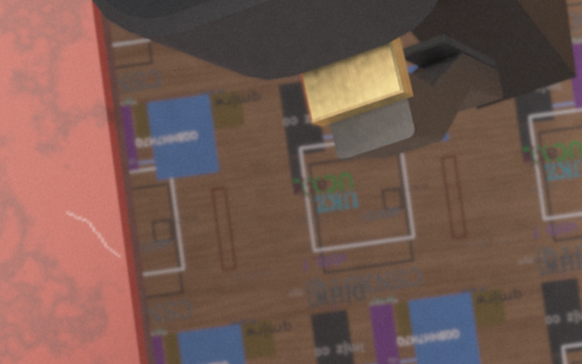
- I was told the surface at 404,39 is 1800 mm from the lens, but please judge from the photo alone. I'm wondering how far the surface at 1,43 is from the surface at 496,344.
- The 3D distance between the surface at 496,344 and the surface at 1,43 comes to 853 mm.
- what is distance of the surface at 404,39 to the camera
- The depth of the surface at 404,39 is 1430 mm.
